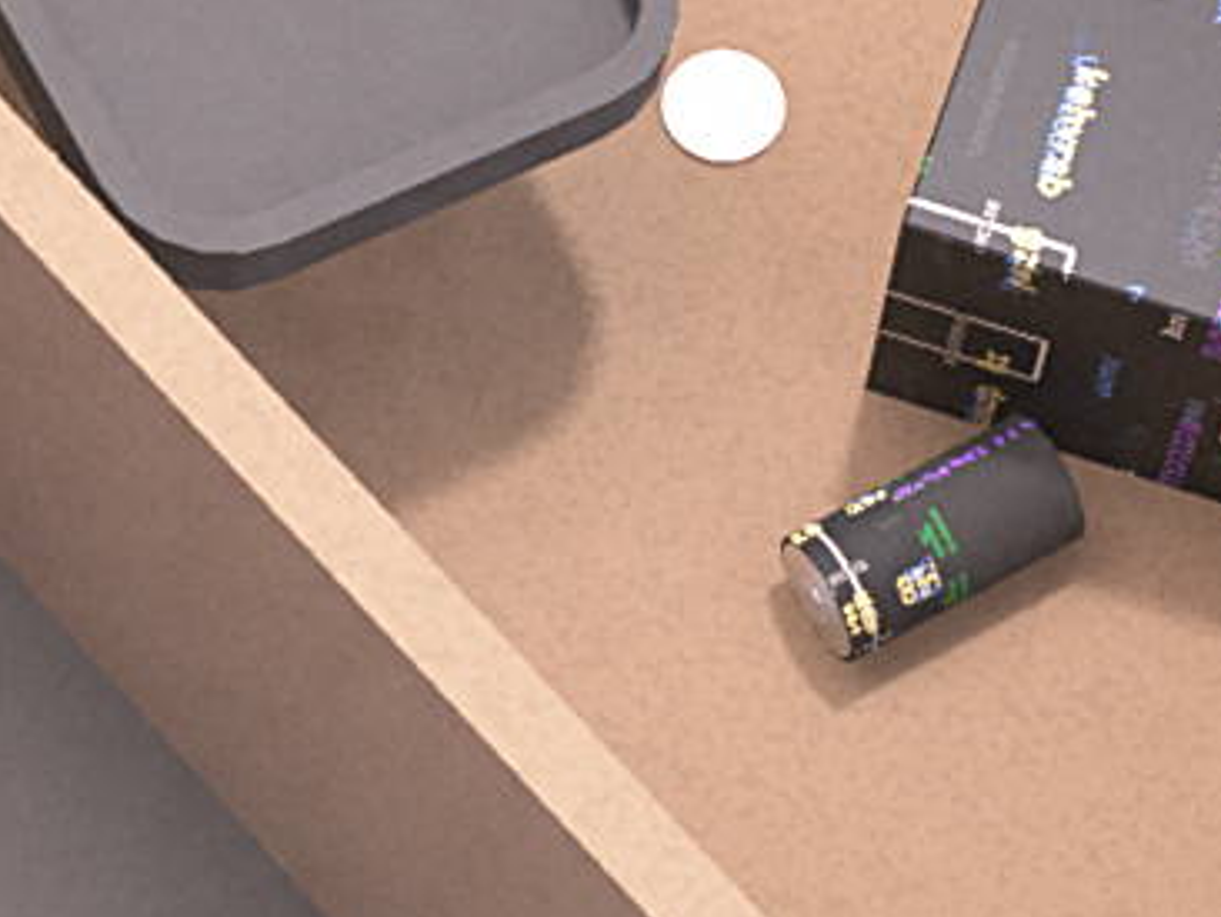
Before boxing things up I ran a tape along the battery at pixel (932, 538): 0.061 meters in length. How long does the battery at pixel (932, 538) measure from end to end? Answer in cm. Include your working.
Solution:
True size = 6.1 cm (given)
So the length is 6.1 cm.
